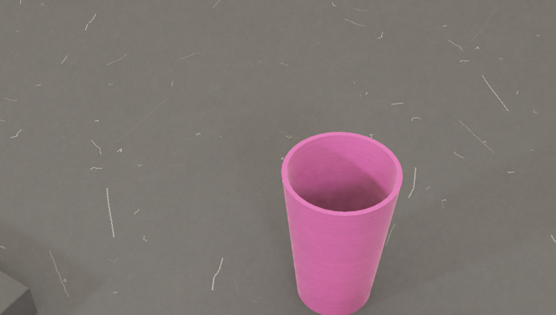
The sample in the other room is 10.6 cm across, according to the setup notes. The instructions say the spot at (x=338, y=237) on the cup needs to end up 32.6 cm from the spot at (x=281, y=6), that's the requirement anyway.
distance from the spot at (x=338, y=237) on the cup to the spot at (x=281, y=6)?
Around 40.2 cm.

